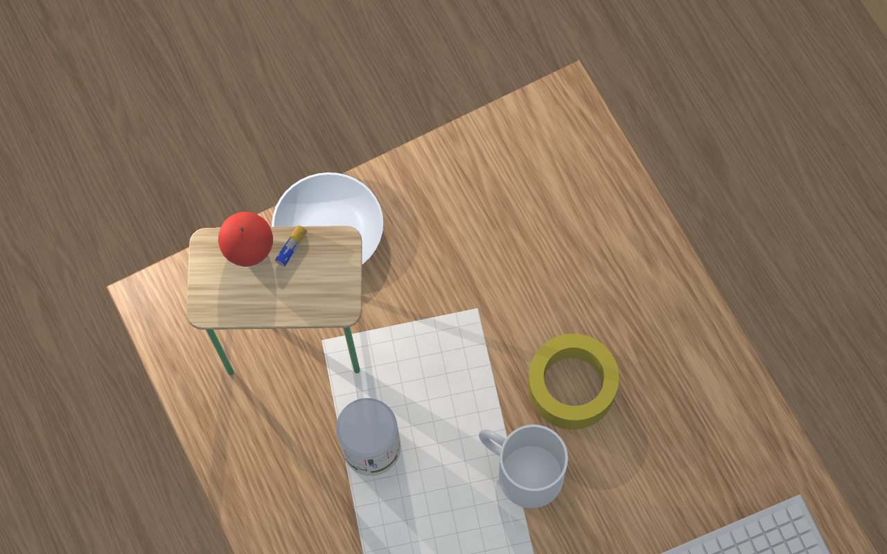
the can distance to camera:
2 meters
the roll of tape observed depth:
2.1 meters
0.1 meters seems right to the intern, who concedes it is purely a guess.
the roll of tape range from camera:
2.1 meters
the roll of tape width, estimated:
0.1 meters
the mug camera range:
2.1 meters
